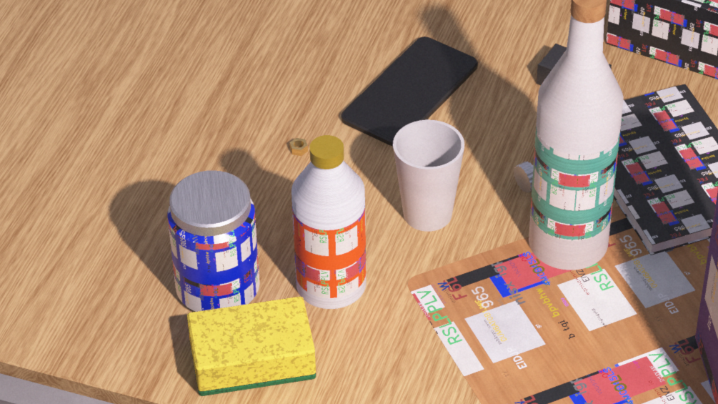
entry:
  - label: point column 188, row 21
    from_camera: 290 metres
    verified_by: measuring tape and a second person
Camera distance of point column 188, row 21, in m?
That 290 metres doesn't fit this picture. I'd estimate 2.21 metres.
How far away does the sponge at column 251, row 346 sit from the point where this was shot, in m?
About 1.84 metres.
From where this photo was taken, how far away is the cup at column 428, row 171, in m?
1.92 metres.
